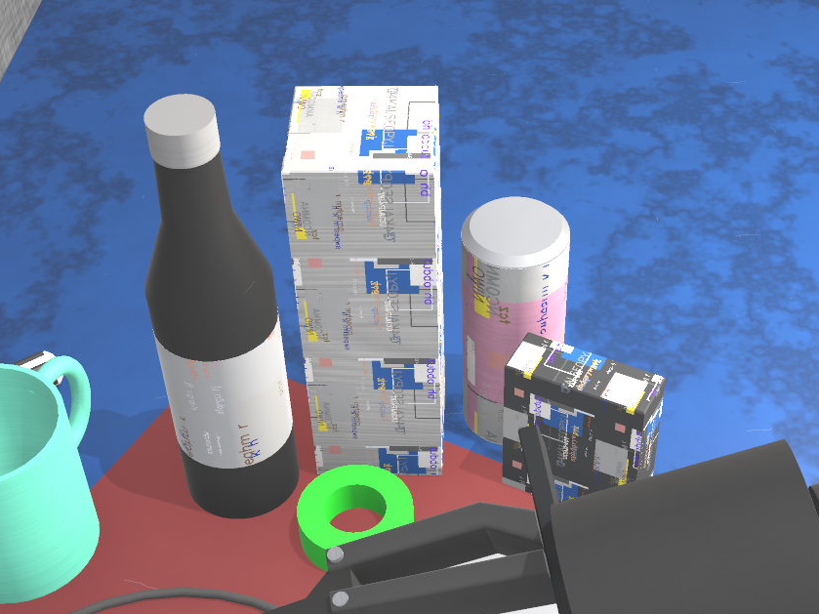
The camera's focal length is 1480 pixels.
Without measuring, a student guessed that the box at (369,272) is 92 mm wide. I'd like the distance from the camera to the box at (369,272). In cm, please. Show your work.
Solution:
Physical span ~ 6.9 cm
Edge pixels: (293, 282), (442, 278)
Span in the image = sqrt((442 - 293)**2 + (282 - 278)**2) = 149 px
Distance = focal length * physical span / span in the image = 1480 * 6.9 / 149 = 68.5 cm
